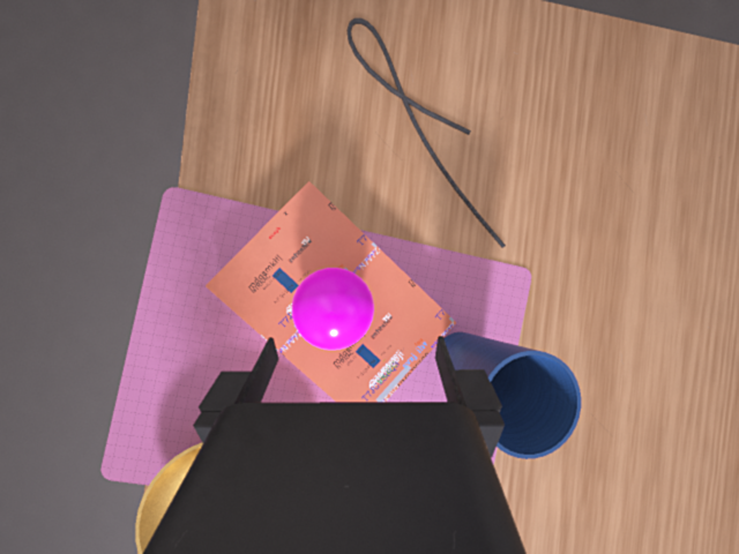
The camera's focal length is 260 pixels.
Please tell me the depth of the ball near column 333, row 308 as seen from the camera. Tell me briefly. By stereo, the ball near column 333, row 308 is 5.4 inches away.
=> 5.4 inches, going by the figure you gave.
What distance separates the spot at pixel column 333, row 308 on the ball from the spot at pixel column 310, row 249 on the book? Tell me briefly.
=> I get 2.5 inches.
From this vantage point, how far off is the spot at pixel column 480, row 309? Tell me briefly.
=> 8.8 inches from the camera.
